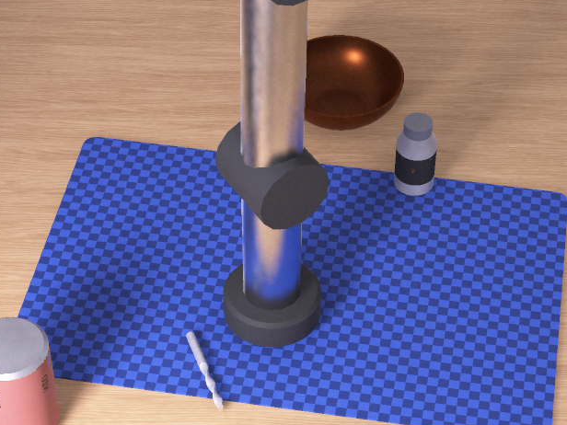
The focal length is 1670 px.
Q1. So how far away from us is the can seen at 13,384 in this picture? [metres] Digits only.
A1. 1.46

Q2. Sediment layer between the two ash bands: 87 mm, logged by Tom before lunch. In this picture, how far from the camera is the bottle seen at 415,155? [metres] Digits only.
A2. 1.73

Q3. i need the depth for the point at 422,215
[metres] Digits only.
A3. 1.75

